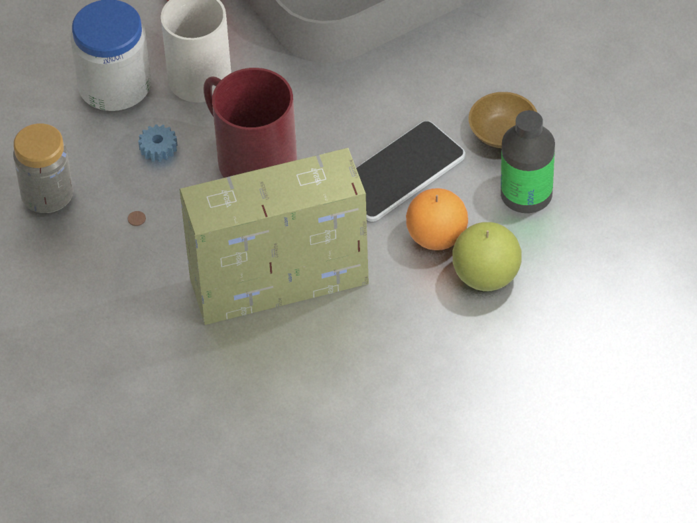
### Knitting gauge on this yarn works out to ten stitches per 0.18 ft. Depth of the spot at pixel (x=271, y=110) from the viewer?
approximately 10.8 ft

